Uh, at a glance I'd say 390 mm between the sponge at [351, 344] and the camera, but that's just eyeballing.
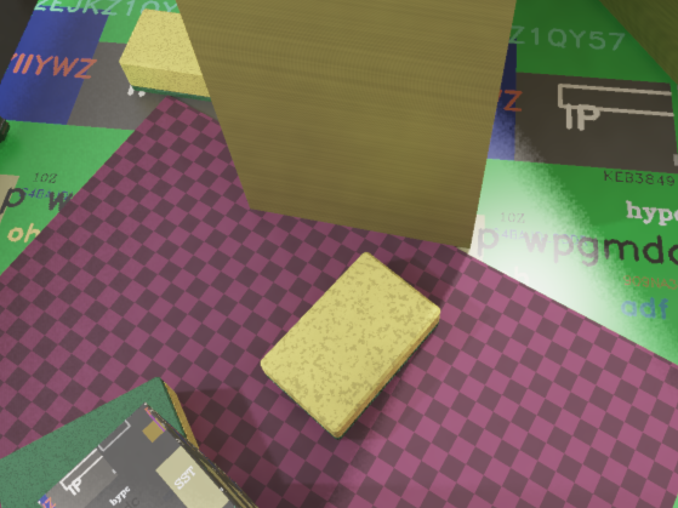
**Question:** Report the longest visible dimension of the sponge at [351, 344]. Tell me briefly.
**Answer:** 104 mm end to end.

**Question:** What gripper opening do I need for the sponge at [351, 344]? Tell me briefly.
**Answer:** 70 mm, roughly.

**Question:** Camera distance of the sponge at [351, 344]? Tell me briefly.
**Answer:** Roughly 493 mm.

